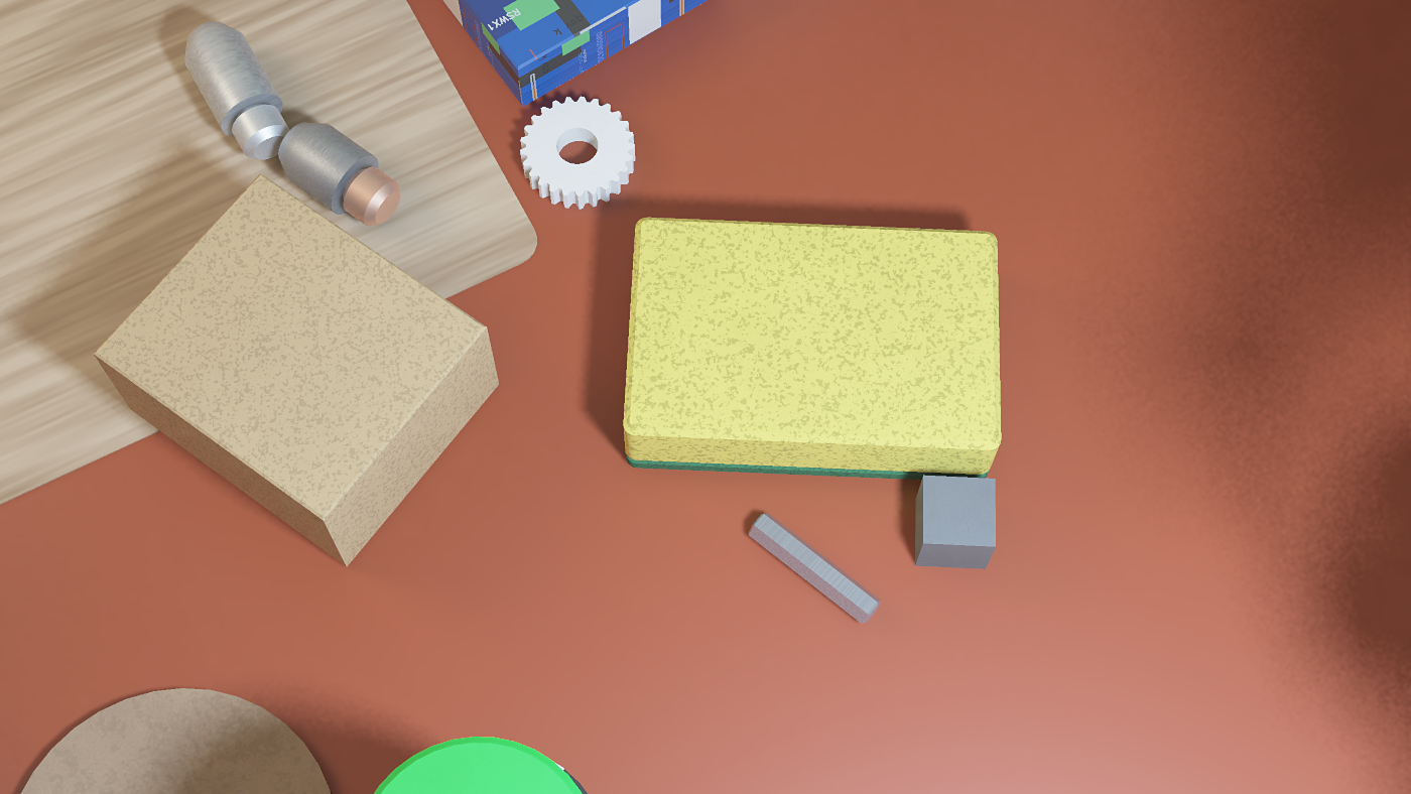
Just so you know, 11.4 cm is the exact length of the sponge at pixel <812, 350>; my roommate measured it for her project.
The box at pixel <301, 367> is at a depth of 58.6 cm.
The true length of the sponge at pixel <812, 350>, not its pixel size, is 11.4 cm.
